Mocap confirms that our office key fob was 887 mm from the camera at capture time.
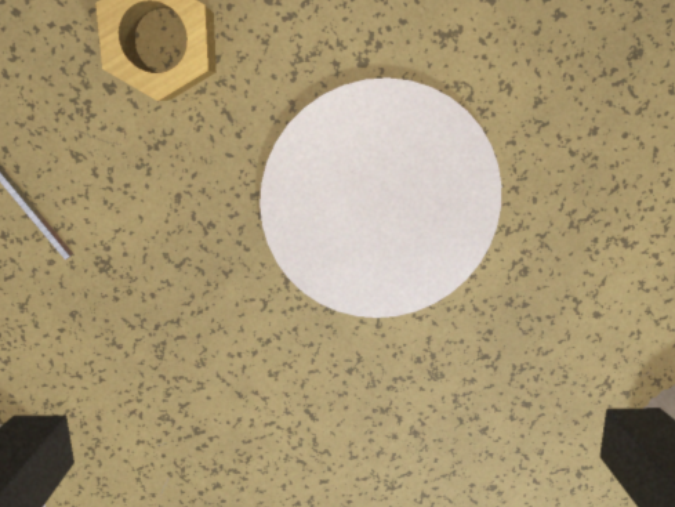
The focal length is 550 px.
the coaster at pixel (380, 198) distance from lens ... 196 mm
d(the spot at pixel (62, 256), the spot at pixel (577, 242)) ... 191 mm
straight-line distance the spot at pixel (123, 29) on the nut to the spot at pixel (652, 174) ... 190 mm
